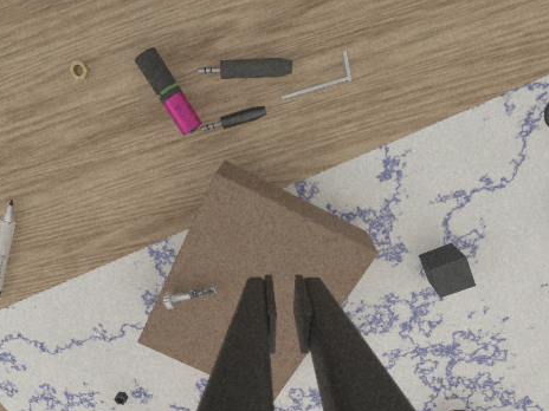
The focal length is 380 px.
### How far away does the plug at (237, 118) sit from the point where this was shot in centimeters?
About 23.2 cm

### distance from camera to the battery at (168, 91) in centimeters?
About 22.2 cm

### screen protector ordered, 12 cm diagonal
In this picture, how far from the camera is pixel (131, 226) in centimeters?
About 26.3 cm

